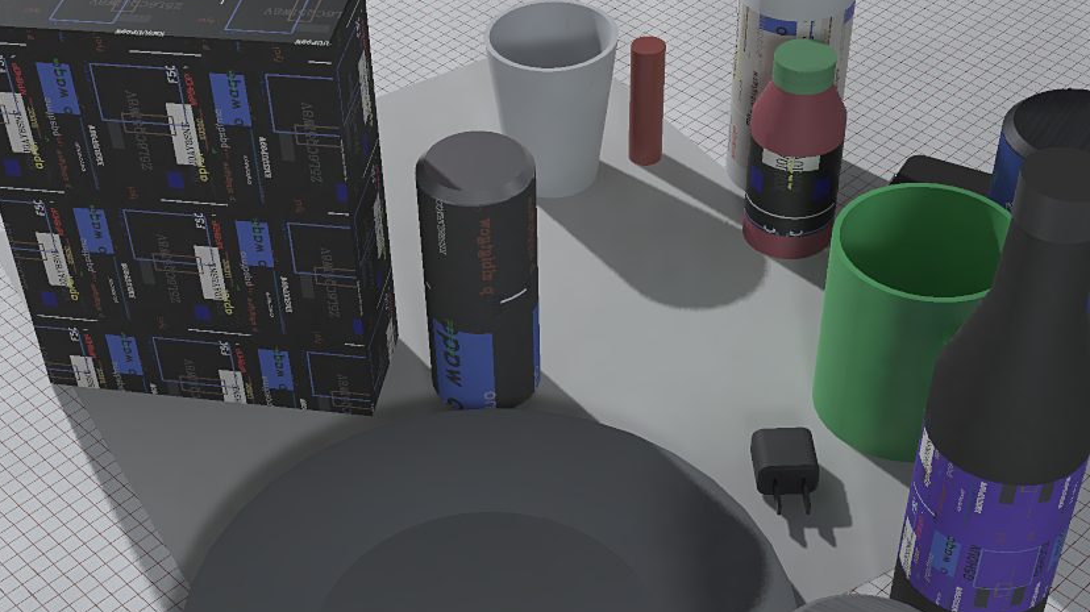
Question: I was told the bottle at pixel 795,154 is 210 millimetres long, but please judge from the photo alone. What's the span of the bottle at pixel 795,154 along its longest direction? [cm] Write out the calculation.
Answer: Depth ≈ 85.9 cm
Edge pixels: (782, 258), (808, 40)
Size in the image = √((808 − 782)² + (258 − 40)²) = 220 px
Focal length ≈ 1700 px
Actual size = depth × size in the image ÷ focal length = 85.9 × 220 ÷ 1700 = 11.1 cm
